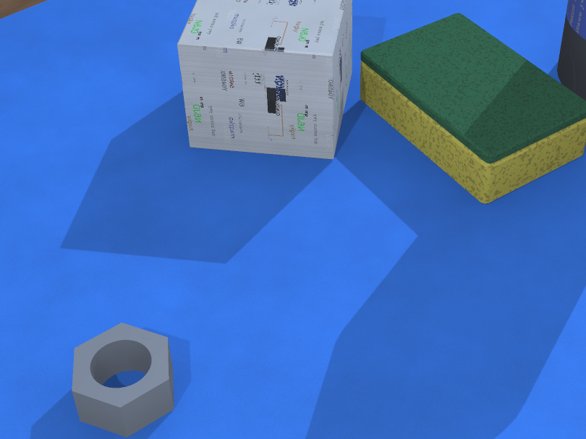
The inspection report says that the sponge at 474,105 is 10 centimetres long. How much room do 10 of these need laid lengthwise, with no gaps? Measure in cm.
100 cm.
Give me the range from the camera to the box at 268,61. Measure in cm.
45.1 cm.
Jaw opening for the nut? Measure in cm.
3.5 cm.
